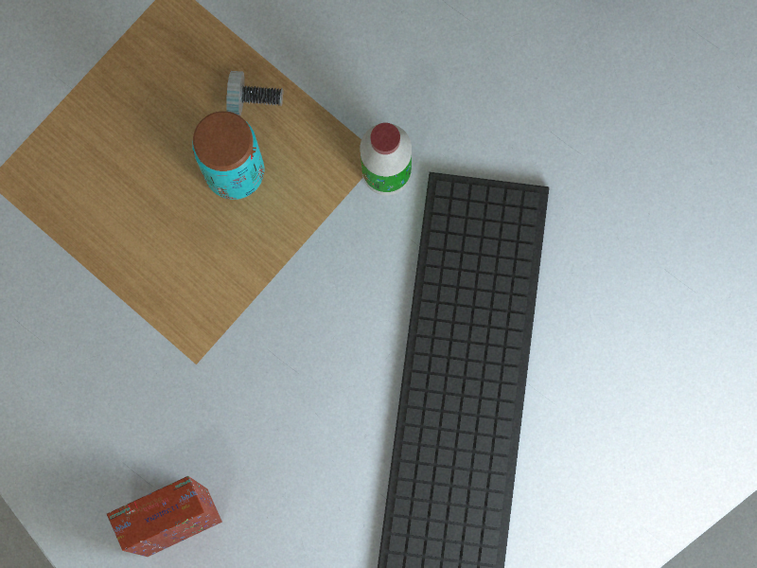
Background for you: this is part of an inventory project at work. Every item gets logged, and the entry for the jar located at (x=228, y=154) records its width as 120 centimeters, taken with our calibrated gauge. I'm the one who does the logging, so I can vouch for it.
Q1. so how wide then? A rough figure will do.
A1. Roughly 6 centimeters. The 120 centimeters figure must have the wrong number or unit.

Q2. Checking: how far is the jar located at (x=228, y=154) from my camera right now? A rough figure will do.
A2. 181 centimeters.

